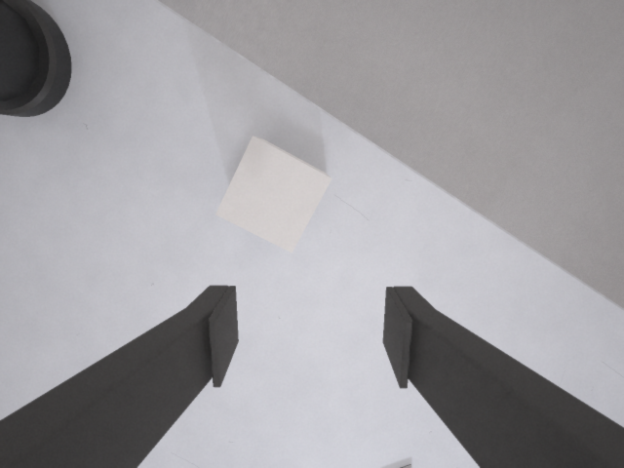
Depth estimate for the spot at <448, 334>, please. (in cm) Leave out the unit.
8.5
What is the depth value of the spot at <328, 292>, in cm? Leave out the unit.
31.6
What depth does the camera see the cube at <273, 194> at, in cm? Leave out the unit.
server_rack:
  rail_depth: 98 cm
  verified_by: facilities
23.3
